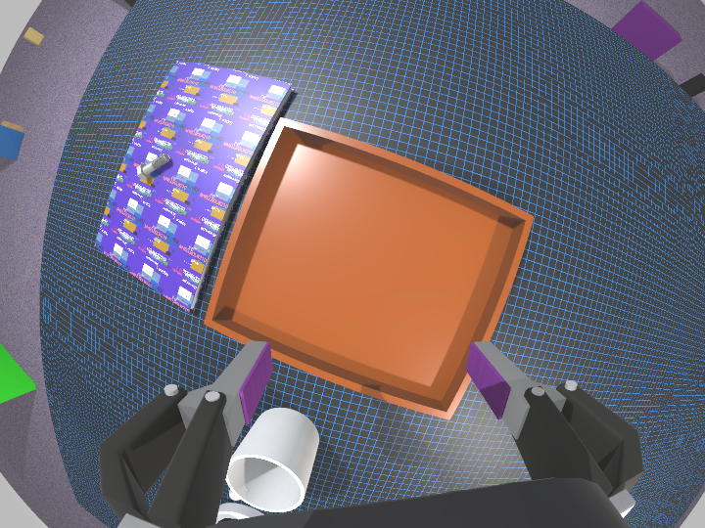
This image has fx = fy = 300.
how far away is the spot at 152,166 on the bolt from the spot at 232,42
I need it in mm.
~170 mm

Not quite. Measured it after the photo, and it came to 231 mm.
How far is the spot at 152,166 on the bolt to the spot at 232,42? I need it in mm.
231 mm

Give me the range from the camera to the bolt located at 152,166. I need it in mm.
~328 mm

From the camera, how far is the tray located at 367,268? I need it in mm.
~344 mm

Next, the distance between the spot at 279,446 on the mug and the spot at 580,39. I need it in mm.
~784 mm

